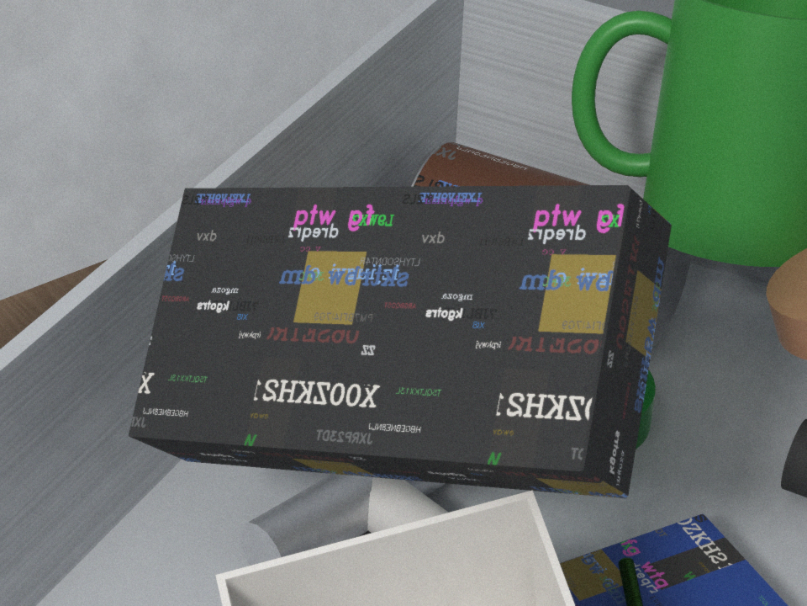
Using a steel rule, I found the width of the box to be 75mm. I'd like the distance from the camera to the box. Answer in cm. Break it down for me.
Actual size: about 7.5 cm, as given
Edges: (387, 478), (412, 187)
Apparent size = sqrt((412 - 387)^2 + (478 - 187)^2) = 292 px
Focal length: about 1980 px
Depth = focal length * actual size / apparent size = 1980 * 7.5 / 292 = 50.9 cm
